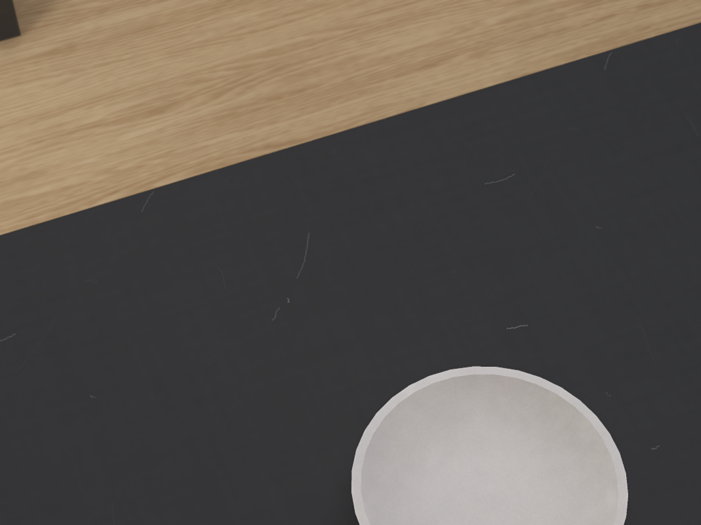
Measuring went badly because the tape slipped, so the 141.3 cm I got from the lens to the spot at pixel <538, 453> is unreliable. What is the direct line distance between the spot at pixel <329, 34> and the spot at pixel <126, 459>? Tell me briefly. Looks like 115.2 cm.
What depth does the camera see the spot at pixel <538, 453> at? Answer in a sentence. I'd say 50.7 cm.
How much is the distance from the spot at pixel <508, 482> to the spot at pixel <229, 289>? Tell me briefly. Straight line: 12.5 cm.
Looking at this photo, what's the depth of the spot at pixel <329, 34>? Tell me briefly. Roughly 162.2 cm from the viewpoint.
